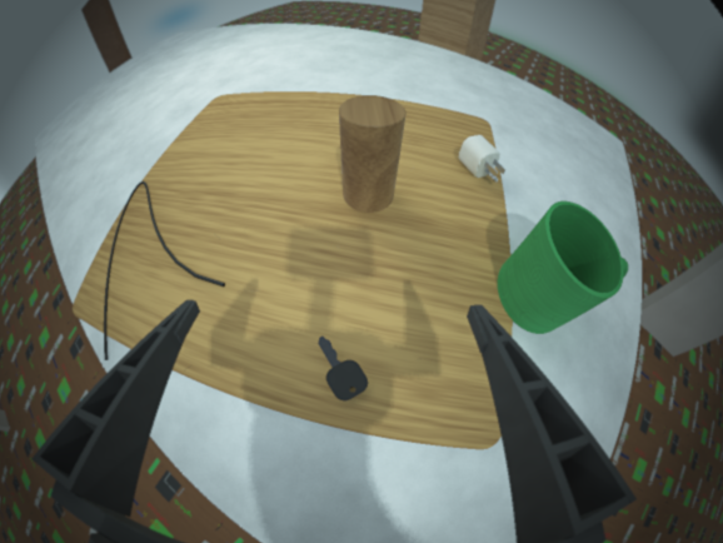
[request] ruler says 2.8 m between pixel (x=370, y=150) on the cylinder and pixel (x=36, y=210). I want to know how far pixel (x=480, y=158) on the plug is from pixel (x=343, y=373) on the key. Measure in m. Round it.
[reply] 0.23
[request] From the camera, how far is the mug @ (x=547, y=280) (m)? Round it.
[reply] 0.15
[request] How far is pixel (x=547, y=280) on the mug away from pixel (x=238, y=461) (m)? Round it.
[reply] 0.23
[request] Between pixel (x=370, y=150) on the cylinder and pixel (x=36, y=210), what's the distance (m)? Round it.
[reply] 2.8
